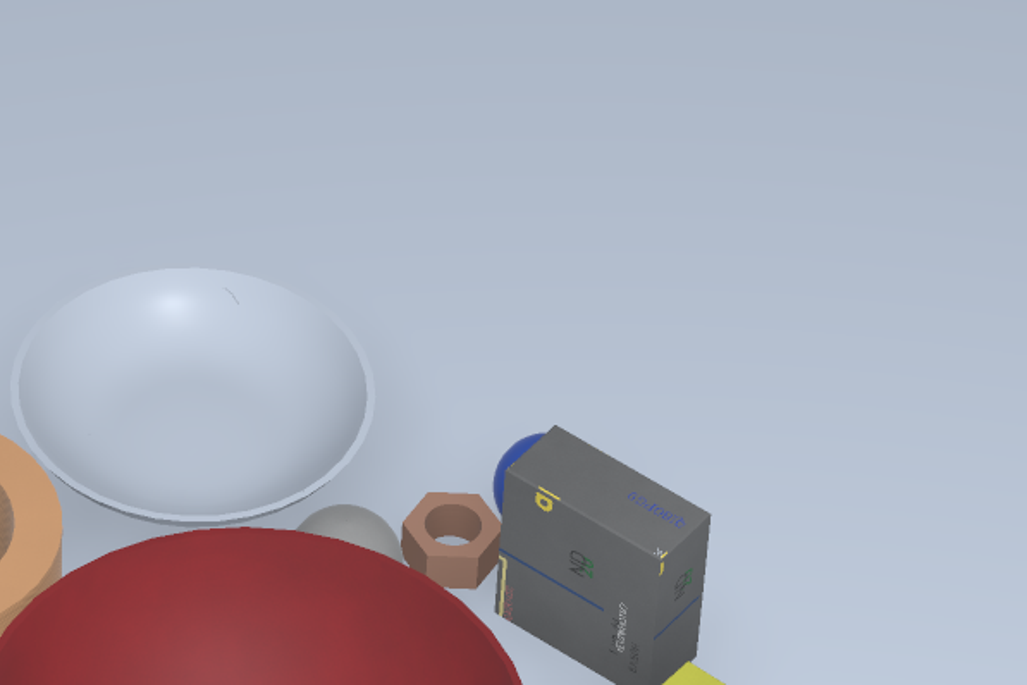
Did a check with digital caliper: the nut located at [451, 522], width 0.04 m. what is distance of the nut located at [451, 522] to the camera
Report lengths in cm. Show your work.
Physical size ~ 4.0 cm (as stated)
Opposite edges: (401, 540), (499, 540)
Size in the image = 499 - 401 = 98 px
Focal length ~ 7530 px
Depth = focal length * physical size / size in the image = 7530 * 4.0 / 98 = 307.3 cm
